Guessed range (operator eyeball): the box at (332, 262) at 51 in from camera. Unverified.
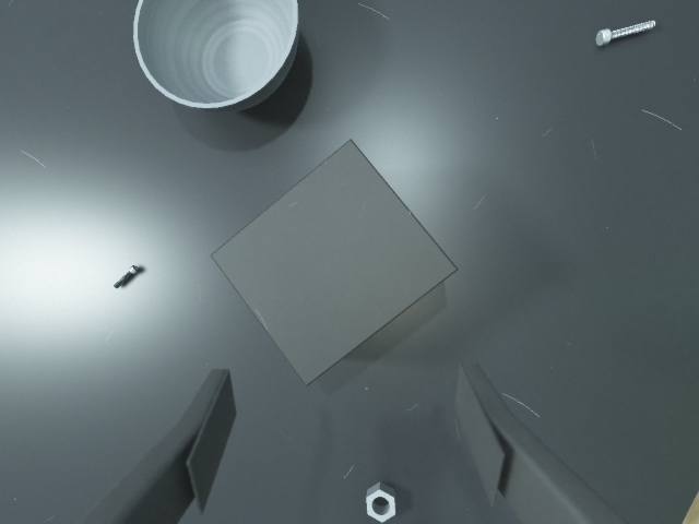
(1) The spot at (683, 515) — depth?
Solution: approx. 9.5 in
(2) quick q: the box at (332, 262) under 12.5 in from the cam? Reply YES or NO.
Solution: YES
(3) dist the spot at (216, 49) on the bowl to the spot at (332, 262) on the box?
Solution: approx. 8.3 in
